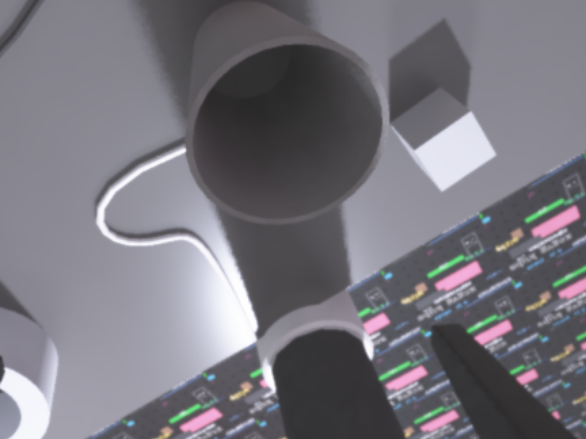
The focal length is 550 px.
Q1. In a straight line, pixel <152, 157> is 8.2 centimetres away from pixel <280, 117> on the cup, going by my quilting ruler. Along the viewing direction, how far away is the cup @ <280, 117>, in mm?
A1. Depth: 281 mm.

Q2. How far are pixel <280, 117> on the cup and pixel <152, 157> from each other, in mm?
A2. I get 82 mm.

